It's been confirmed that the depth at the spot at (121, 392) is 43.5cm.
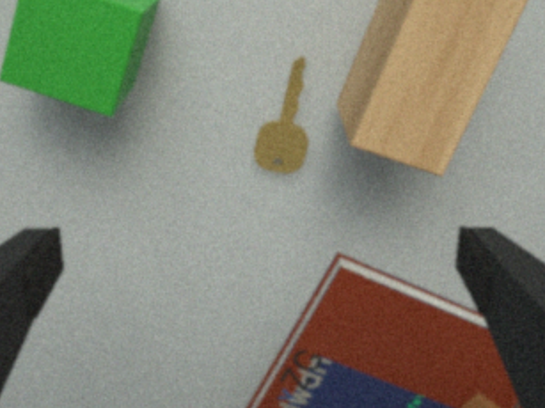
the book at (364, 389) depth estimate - 41.5cm
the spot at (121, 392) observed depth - 43.5cm
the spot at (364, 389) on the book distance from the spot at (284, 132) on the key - 17.3cm
